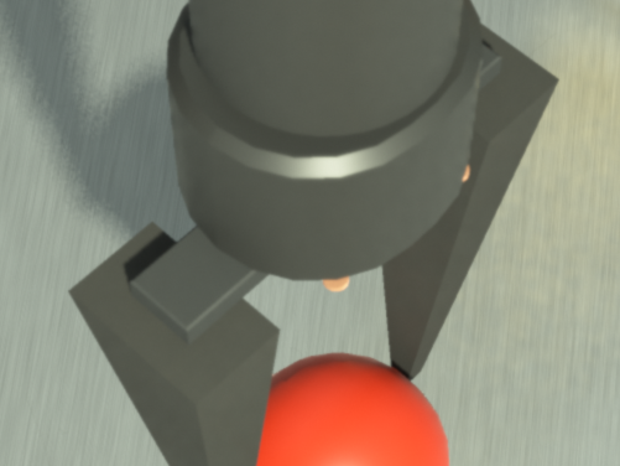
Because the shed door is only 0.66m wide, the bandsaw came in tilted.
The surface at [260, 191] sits 0.308m from the camera.
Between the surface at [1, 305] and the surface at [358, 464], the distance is 0.392m.
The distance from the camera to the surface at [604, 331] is 0.786m.
